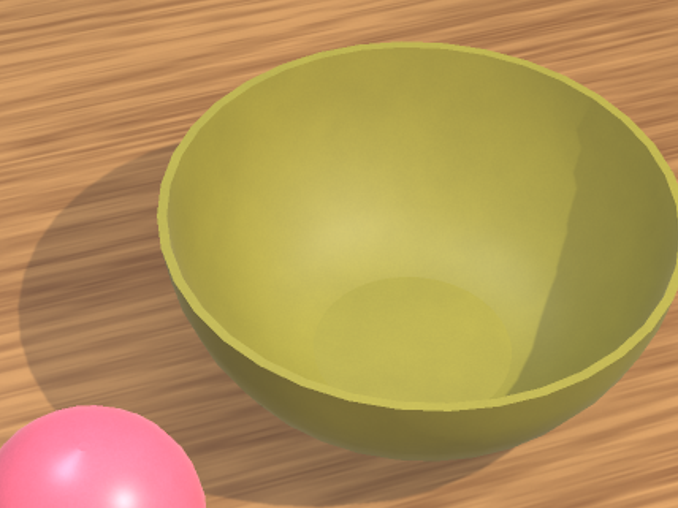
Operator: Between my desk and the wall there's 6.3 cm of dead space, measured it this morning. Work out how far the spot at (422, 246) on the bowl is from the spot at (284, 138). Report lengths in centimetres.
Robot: ~6.2 centimetres.
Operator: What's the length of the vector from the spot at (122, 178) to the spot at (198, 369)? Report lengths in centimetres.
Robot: ~9.7 centimetres.
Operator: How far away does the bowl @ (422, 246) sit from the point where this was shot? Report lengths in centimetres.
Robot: ~72.4 centimetres.
